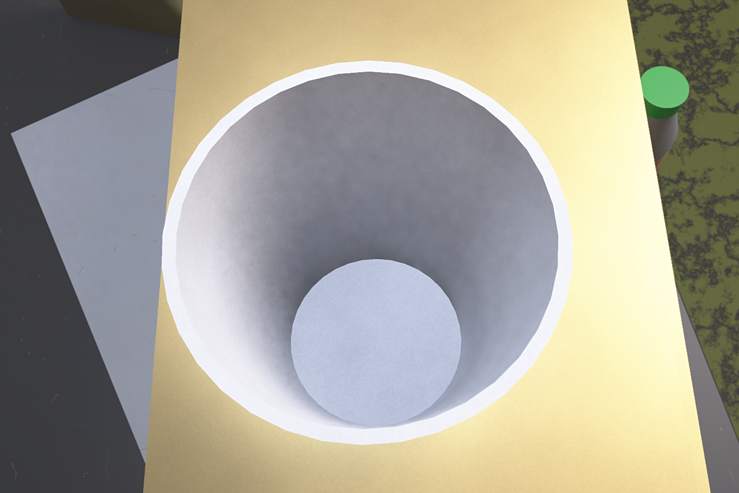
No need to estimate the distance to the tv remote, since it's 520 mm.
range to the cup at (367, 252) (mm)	258
